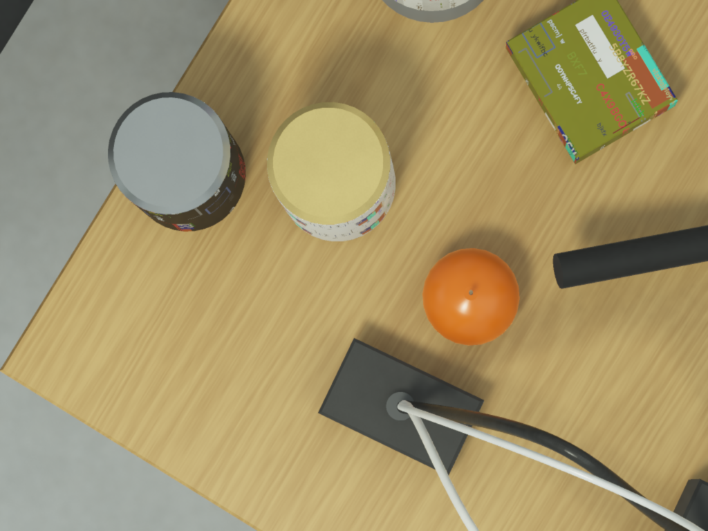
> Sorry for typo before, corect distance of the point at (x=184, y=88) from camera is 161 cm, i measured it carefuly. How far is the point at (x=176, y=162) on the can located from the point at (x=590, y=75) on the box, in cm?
I get 27 cm.
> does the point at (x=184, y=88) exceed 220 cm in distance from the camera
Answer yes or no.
No.
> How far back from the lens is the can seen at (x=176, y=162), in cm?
That's 149 cm.
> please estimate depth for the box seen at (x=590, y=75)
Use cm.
Depth: 157 cm.
